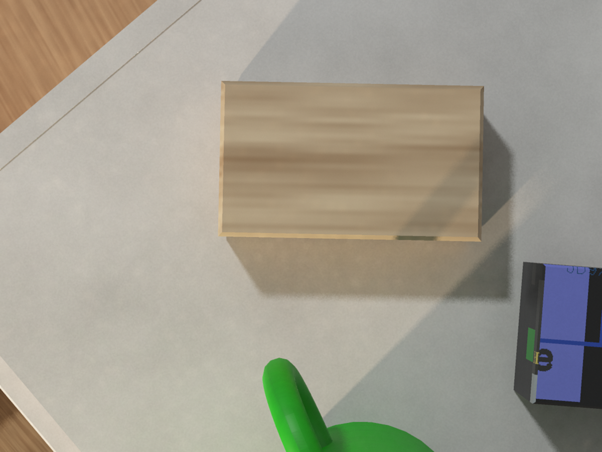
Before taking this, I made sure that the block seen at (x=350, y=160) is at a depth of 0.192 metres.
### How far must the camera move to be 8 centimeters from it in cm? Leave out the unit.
11.2

